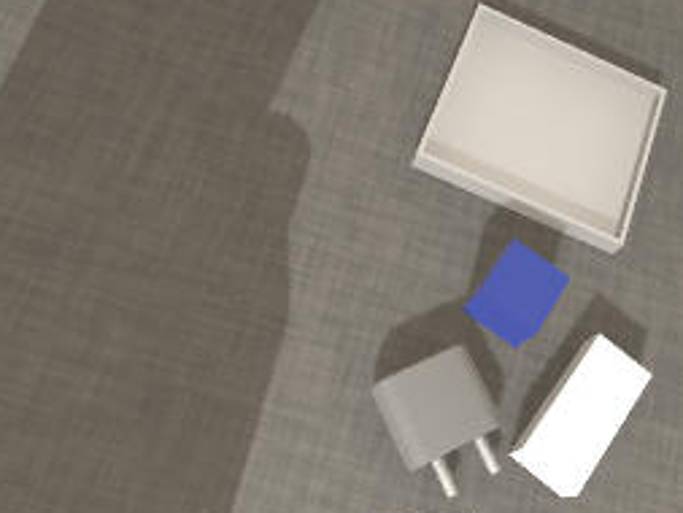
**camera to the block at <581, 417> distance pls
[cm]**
approx. 32.1 centimetres

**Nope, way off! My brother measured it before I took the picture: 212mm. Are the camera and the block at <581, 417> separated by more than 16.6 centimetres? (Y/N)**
Y

